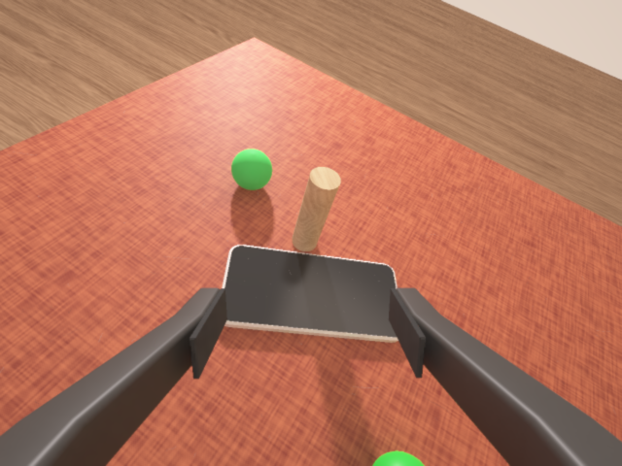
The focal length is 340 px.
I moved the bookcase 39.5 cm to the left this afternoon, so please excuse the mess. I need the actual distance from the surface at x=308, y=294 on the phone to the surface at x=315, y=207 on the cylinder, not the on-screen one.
7.2 cm
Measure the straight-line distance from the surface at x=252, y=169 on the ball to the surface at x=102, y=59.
208.9 cm
